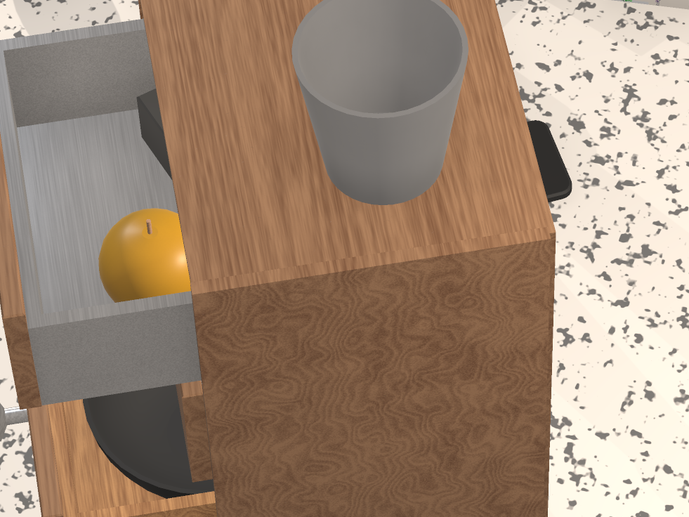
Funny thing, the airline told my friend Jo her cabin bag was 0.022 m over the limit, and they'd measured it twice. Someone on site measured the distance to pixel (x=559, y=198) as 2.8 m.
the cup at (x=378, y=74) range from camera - 2.09 m.
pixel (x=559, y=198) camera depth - 2.8 m.
